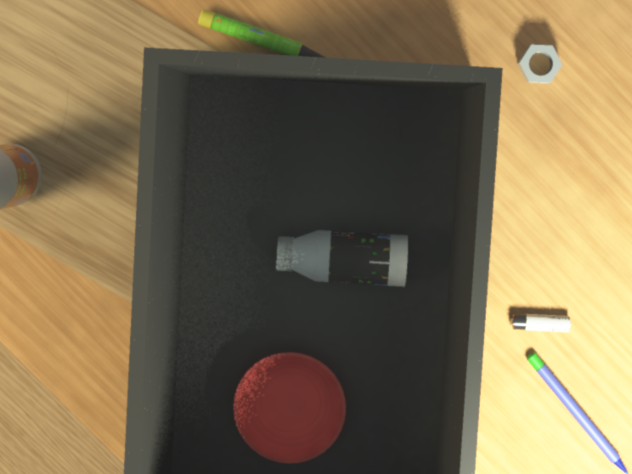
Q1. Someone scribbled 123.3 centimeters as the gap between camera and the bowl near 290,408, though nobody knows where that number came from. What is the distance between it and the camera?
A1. Approx. 125.2 centimeters.

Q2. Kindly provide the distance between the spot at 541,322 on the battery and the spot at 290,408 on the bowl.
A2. Approx. 23.5 centimeters.

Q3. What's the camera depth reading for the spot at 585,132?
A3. Approx. 123.6 centimeters.

